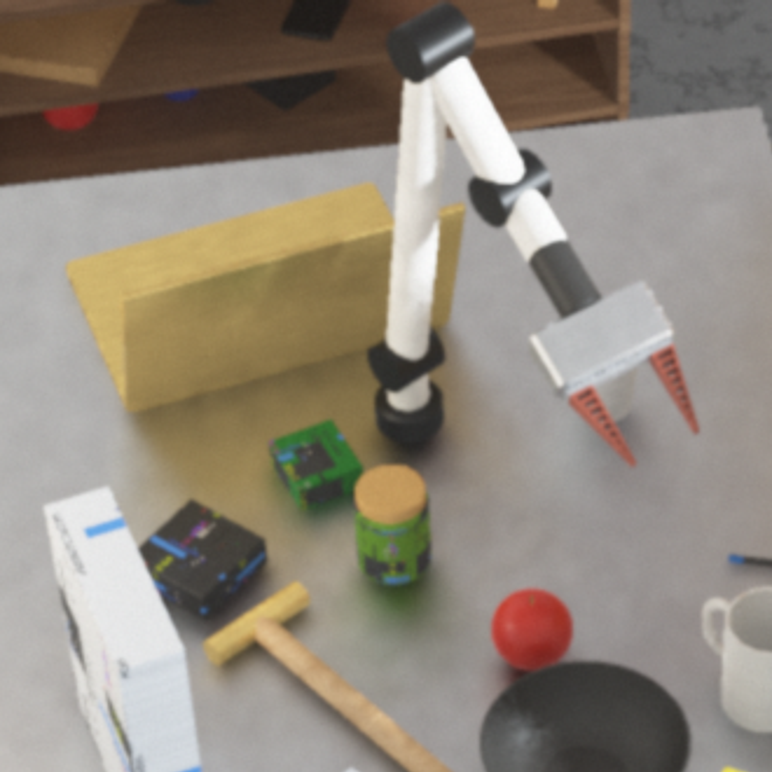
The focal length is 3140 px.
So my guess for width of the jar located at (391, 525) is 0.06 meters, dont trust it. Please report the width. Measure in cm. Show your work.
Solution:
Distance ≈ 296.5 cm
Edge pixels: (357, 527), (429, 523)
Apparent size = √((429 − 357)² + (527 − 523)²) = 72 px
Actual size = distance × apparent size / focal length = 296.5 × 72 / 3140 = 6.8 cm
